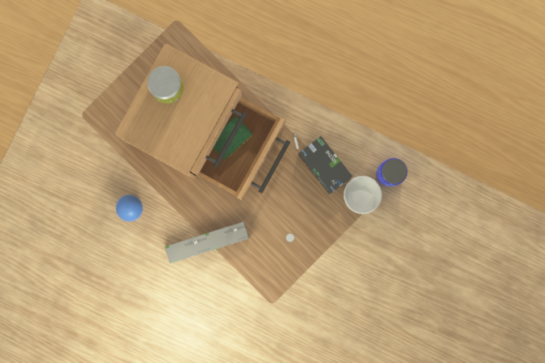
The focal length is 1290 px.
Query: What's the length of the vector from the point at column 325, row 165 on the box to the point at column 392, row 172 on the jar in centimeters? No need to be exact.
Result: 17 cm
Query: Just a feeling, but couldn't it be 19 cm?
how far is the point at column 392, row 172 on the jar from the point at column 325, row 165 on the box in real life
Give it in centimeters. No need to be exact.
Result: 17 cm
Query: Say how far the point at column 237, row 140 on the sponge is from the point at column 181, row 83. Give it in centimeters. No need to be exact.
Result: 32 cm
